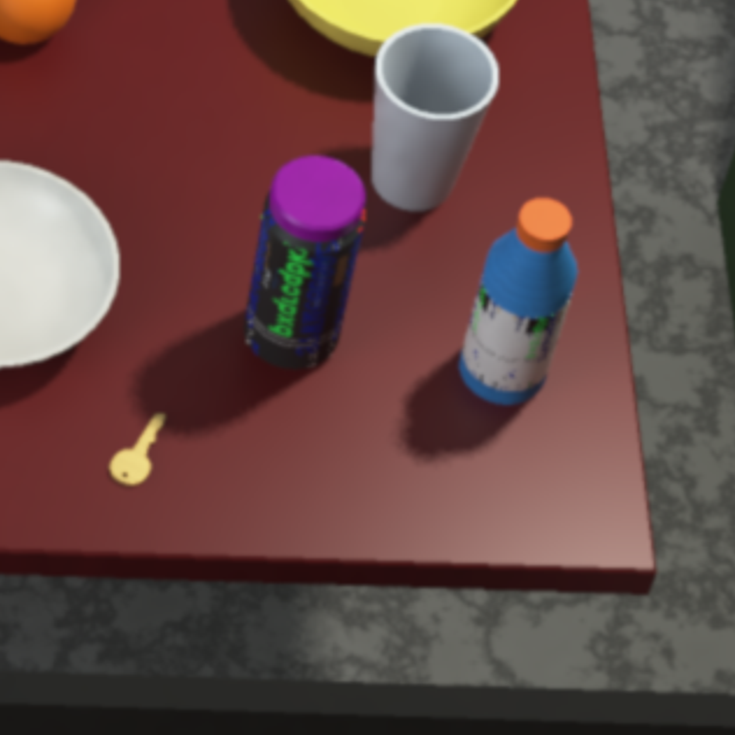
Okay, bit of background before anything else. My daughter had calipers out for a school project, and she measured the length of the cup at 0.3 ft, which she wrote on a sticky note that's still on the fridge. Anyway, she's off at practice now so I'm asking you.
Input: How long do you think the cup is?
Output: I'll go with the given 0.3 ft.
